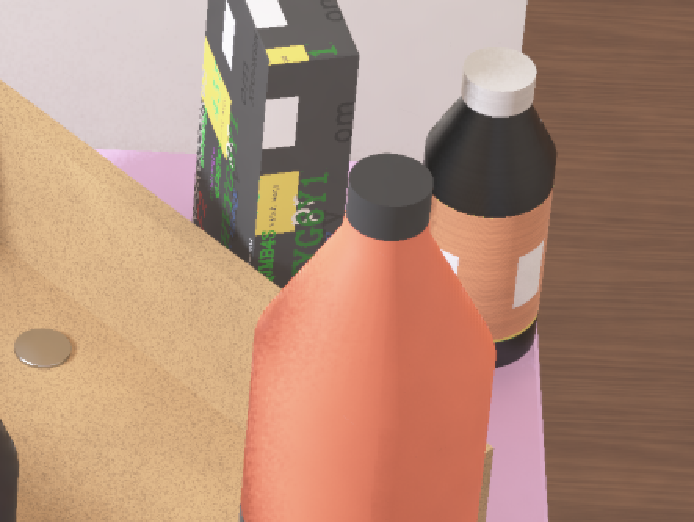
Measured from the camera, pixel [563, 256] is 3.8 m away.
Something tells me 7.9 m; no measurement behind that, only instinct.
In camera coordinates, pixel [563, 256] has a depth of 3.8 m.
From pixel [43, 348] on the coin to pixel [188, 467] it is 0.1 m.
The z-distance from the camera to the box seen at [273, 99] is 2.4 m.
